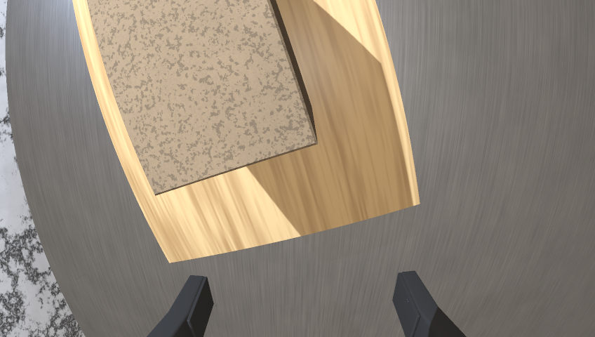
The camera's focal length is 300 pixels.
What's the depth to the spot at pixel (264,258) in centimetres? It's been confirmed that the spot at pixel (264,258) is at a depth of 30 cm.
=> 30 cm
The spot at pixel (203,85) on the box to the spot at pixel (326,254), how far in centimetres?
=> 22.9 cm
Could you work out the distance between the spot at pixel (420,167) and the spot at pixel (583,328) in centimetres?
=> 64.9 cm
